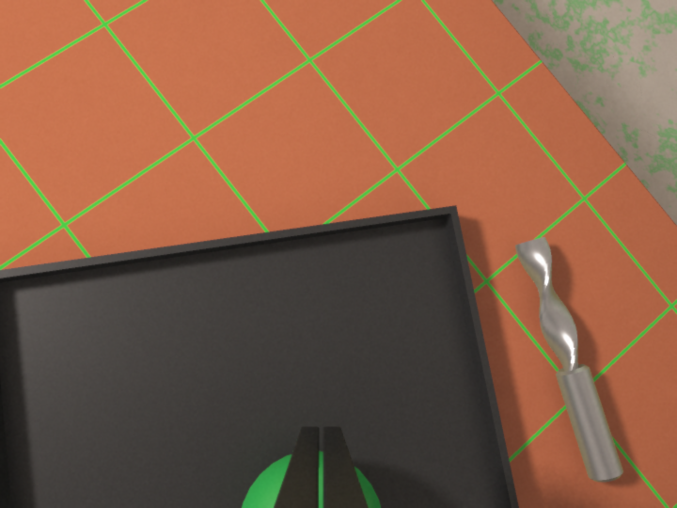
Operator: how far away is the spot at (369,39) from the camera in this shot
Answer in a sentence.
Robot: The spot at (369,39) is at a depth of 22.6 cm.
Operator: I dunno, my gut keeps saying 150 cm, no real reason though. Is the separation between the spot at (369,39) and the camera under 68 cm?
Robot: yes
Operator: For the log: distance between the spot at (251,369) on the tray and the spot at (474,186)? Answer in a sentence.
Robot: In the real scene, the spot at (251,369) on the tray and the spot at (474,186) are separated by 10.8 cm, point to point.
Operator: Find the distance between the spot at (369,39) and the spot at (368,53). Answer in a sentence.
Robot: The Euclidean distance from the spot at (369,39) to the spot at (368,53) measures 0.6 cm.
